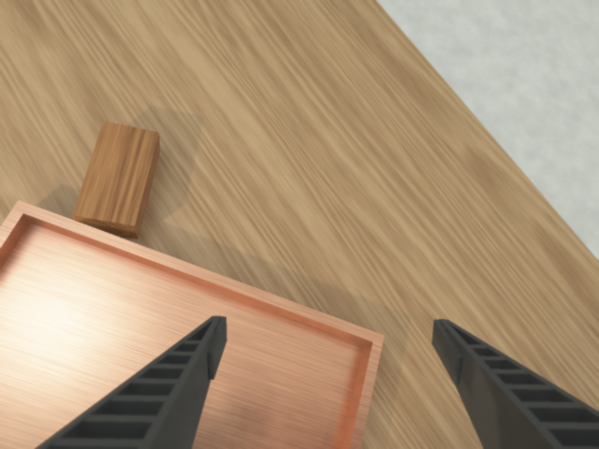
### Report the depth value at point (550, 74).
About 1.597 m.

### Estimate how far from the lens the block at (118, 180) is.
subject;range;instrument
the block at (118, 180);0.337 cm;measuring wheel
0.337 cm can't be right. It looks like about 0.337 m.

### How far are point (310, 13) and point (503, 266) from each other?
It comes to 0.332 m.

